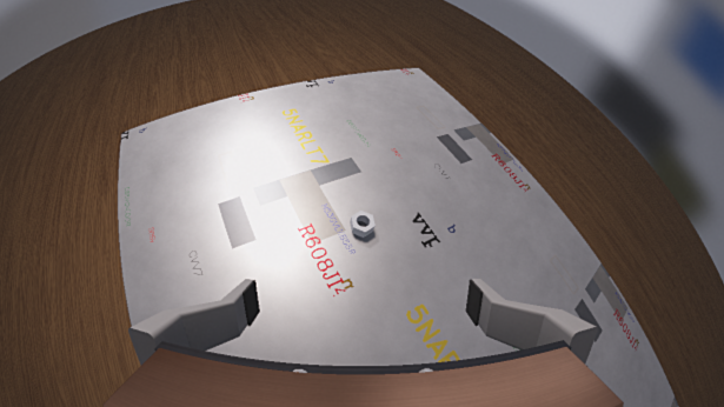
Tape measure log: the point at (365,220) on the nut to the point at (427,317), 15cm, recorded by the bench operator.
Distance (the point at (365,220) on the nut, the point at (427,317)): 15cm
